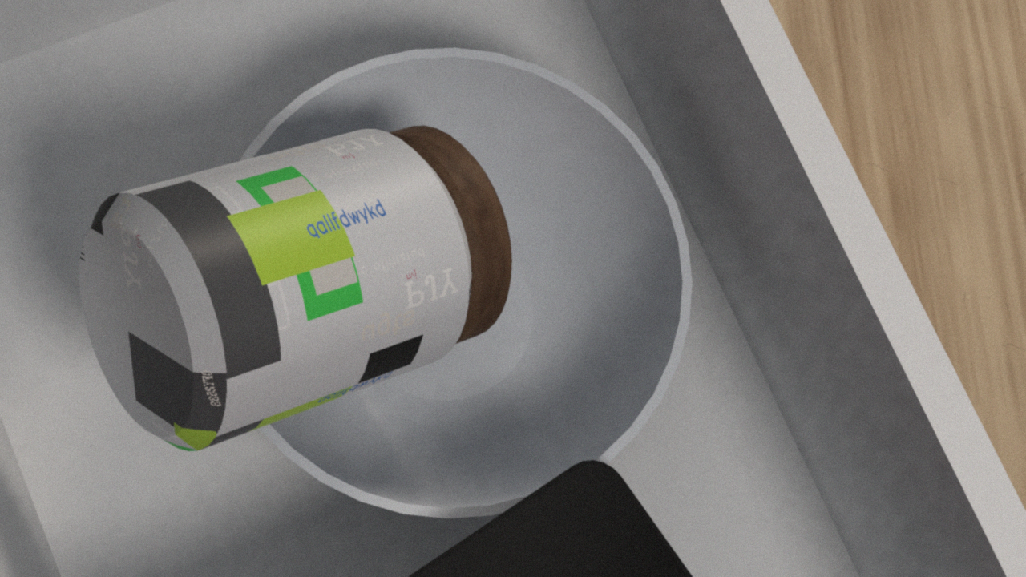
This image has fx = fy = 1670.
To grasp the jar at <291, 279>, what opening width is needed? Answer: About 6.9 centimetres.
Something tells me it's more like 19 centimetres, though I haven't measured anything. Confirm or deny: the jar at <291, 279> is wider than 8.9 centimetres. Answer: no
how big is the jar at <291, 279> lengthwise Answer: It measures roughly 12 centimetres.
